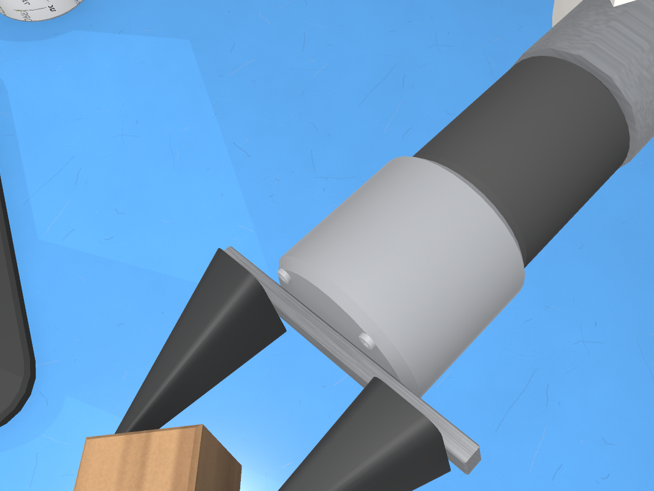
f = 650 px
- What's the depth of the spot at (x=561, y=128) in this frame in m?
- The spot at (x=561, y=128) sits 0.194 m from the camera.
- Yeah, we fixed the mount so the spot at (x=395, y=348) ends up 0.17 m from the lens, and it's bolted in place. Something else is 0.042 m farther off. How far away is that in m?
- It works out to 0.212 m.
